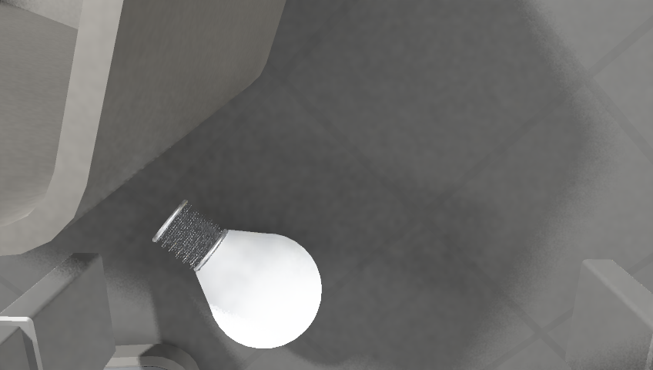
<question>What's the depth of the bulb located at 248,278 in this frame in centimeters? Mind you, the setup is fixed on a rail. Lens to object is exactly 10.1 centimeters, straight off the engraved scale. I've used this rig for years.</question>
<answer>10.1</answer>
